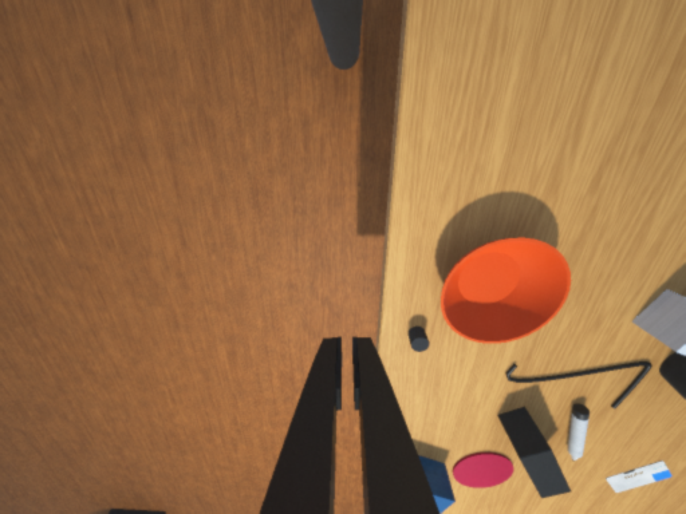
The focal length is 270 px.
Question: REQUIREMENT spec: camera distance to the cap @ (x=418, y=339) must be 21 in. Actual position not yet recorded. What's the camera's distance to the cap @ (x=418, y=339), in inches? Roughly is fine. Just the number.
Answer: 12

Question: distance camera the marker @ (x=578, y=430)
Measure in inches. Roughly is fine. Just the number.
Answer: 15

